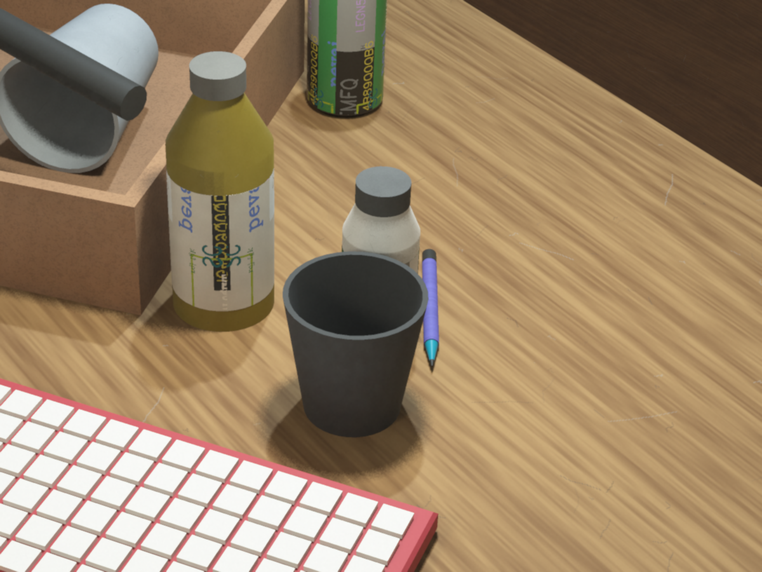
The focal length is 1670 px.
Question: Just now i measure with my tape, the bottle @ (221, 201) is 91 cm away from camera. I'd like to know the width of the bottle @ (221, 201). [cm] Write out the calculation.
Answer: Depth = 91.0 cm (given)
Endpoints: (167, 192), (273, 190)
Size in pixels = √((273 - 167)² + (192 - 190)²) = 106 px
Real size = depth · size in pixels / focal length = 91.0 · 106 / 1670 = 5.8 cm
